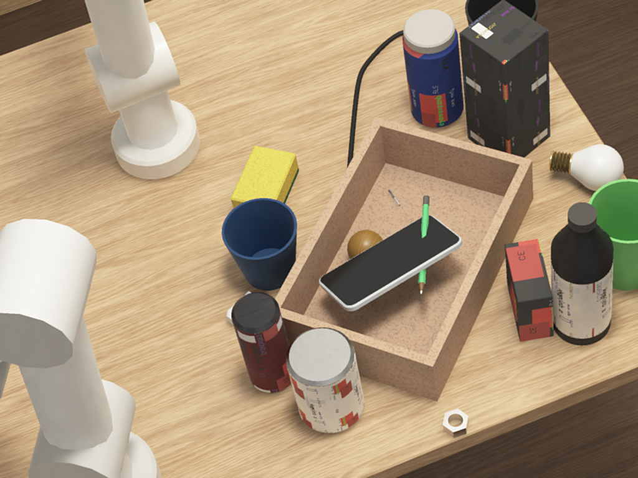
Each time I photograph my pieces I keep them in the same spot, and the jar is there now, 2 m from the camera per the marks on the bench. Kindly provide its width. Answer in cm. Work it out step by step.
Distance ~ 200.0 cm, as given
Edges: (406, 70), (460, 66)
Apparent size = sqrt((460 - 406)**2 + (70 - 66)**2) = 54 px
Focal length ~ 1640 px
True size = distance * apparent size / focal length = 200.0 * 54 / 1640 = 6.6 cm
